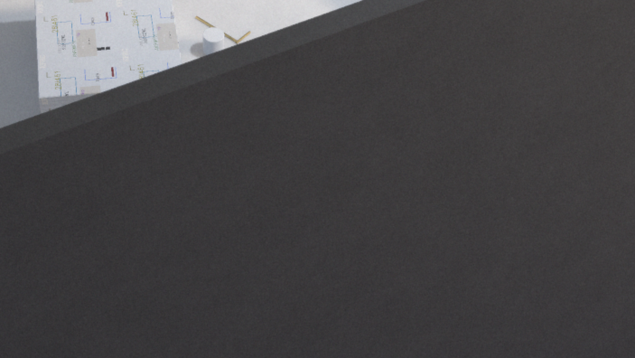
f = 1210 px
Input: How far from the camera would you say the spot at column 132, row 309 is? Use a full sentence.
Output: The range from the camera to the spot at column 132, row 309 is 917 mm.
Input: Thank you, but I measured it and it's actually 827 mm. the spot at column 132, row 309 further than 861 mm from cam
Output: no
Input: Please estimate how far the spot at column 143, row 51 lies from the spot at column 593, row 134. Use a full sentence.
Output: Measured point to point, the spot at column 143, row 51 and the spot at column 593, row 134 are 495 mm apart.
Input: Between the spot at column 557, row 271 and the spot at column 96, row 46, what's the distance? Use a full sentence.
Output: Measured in 3D, the distance from the spot at column 557, row 271 to the spot at column 96, row 46 is 525 mm.
